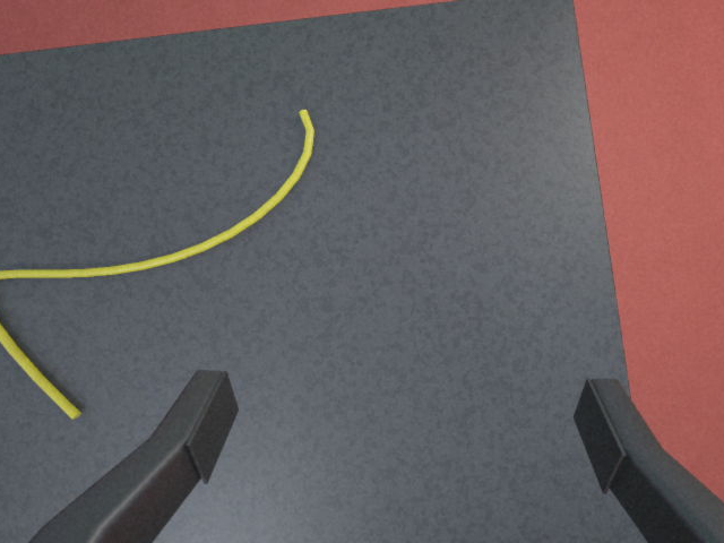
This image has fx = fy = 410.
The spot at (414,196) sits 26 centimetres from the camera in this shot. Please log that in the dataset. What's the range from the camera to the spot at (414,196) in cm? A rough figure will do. The spot at (414,196) is at a depth of 26 centimetres.
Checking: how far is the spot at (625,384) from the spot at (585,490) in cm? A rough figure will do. The Euclidean distance from the spot at (625,384) to the spot at (585,490) measures 7 centimetres.
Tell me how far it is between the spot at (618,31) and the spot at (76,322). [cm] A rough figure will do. As the crow flies, the spot at (618,31) to the spot at (76,322) is 91 centimetres.
